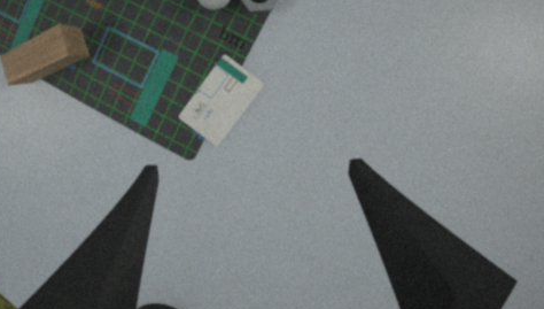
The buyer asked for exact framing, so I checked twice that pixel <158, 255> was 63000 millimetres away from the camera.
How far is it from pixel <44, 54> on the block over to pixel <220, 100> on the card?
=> 198 millimetres
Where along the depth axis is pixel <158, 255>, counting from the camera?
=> About 446 millimetres, going by the photo. Is 63000 millimetres a typo?
